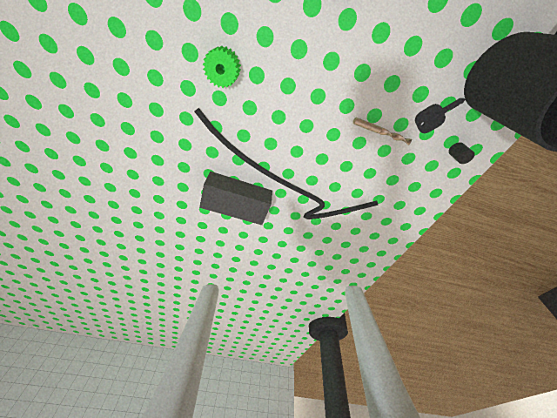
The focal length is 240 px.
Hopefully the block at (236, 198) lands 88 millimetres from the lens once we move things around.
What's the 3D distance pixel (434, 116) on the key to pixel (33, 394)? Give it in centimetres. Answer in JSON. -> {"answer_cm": 96.2}
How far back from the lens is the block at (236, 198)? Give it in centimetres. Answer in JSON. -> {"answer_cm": 30}
